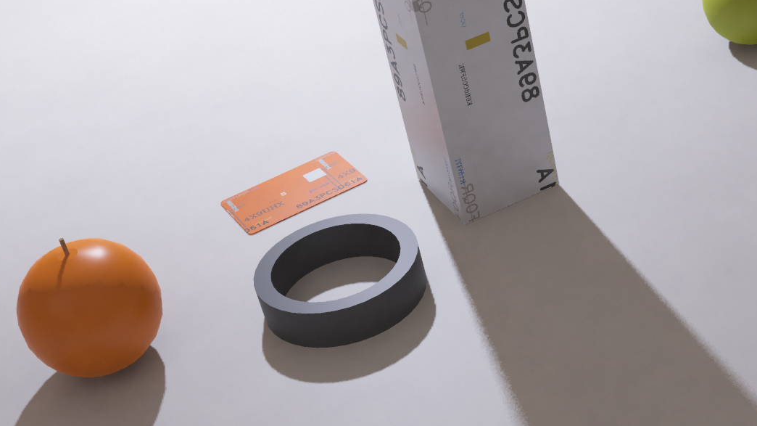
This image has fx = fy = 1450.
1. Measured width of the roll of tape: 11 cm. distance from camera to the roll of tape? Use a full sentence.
The depth of the roll of tape is 93.1 cm.
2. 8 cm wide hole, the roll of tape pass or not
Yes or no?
no
